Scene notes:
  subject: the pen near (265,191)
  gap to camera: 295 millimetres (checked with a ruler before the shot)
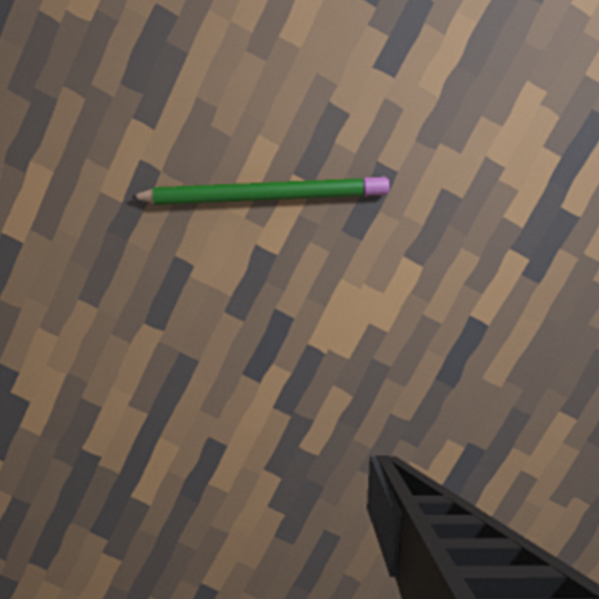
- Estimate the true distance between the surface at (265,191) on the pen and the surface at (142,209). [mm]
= 71
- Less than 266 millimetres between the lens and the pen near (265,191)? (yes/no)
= No.
